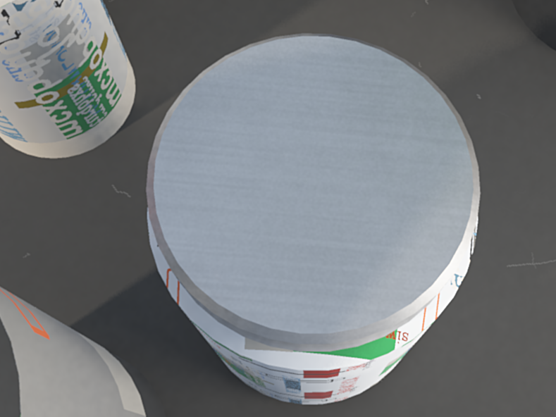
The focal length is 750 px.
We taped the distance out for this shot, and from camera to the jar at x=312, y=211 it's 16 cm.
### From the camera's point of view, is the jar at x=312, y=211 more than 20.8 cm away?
No.

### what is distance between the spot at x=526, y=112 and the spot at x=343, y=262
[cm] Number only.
17.4

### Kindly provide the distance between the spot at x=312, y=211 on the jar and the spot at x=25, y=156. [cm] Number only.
17.4

